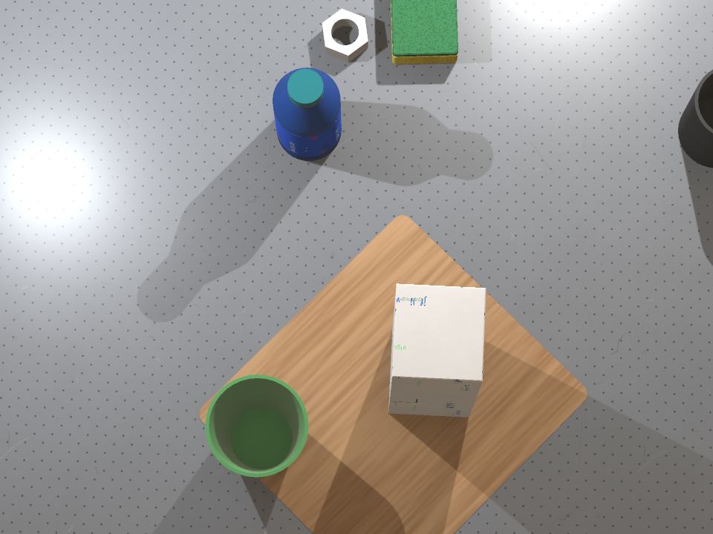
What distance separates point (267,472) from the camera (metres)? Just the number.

1.72

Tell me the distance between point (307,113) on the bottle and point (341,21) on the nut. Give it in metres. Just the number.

0.15

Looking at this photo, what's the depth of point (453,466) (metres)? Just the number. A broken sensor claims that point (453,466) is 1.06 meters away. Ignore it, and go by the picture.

1.8

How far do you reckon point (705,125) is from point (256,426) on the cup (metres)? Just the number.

0.46

